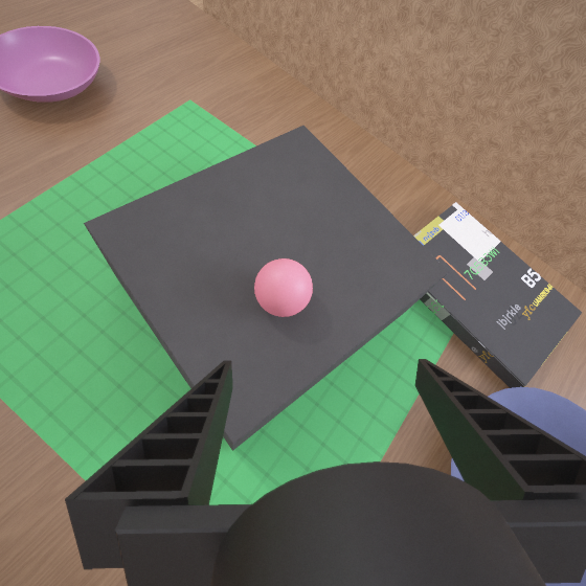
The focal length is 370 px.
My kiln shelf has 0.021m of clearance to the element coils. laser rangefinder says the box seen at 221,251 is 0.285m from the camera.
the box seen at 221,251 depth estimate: 0.285m
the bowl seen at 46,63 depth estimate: 0.468m
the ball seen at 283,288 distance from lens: 0.236m
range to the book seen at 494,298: 0.395m
